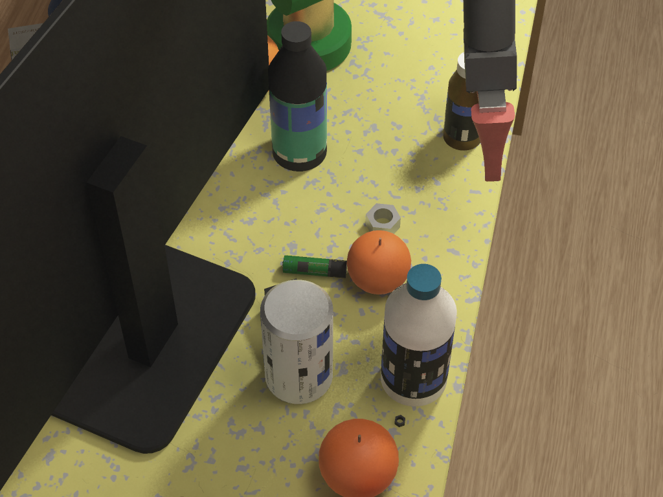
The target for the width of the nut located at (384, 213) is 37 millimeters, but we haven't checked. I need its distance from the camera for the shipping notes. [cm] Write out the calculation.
Physical size: about 3.7 cm
Edge pixels: (365, 216), (400, 220)
Size in pixels = sqrt((400 - 365)^2 + (220 - 216)^2) = 35 px
Focal length: about 1280 px
Distance = focal length * physical size / size in pixels = 1280 * 3.7 / 35 = 135.3 cm
